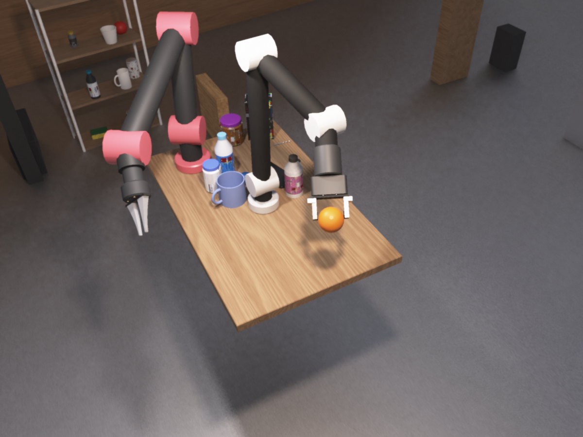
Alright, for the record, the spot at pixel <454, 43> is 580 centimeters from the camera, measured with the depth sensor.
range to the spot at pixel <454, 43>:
580 centimeters
